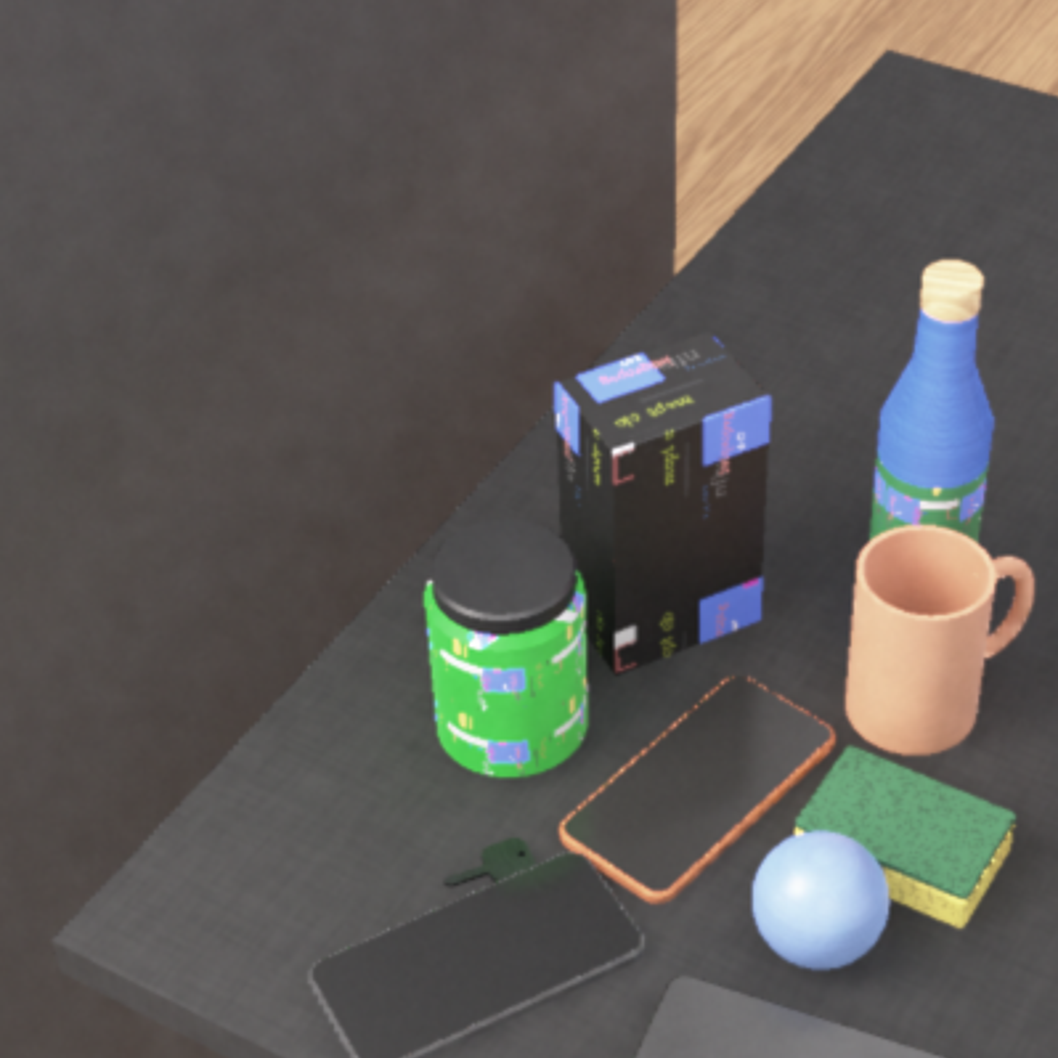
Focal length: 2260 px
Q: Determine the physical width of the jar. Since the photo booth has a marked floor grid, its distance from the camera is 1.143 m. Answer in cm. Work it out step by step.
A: Depth = 114.3 cm, as given
Edges: (430, 655), (583, 641)
Span in pixels = sqrt((583 - 430)^2 + (655 - 641)^2) = 154 px
True span = depth * span in pixels / focal length = 114.3 * 154 / 2260 = 7.8 cm
